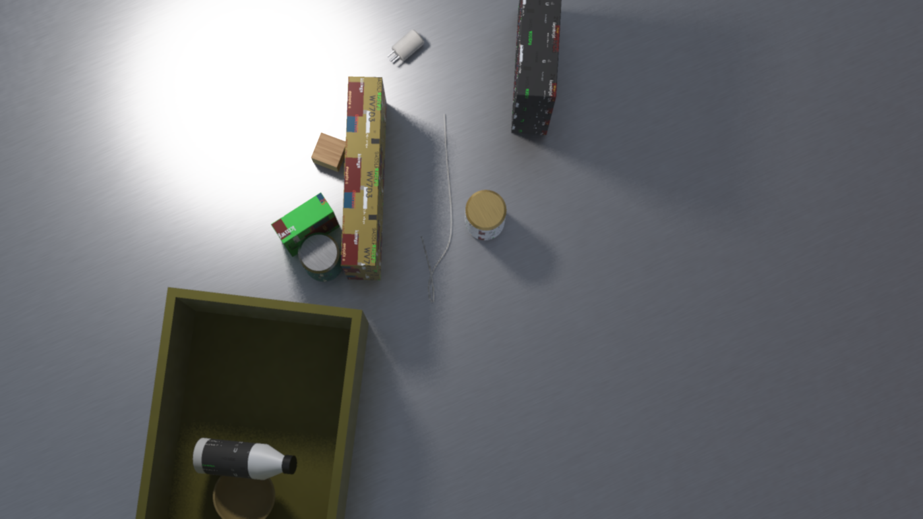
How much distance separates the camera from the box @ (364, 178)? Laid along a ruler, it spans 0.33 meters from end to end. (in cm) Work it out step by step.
Real span = 33.0 cm (from the question)
Edges: (360, 279), (367, 76)
Span in pixels = sqrt((367 - 360)^2 + (279 - 76)^2) = 203 px
Focal length ≈ 1830 px
Distance from the camera = focal length * real span / span in pixels = 1830 * 33.0 / 203 = 297.5 cm
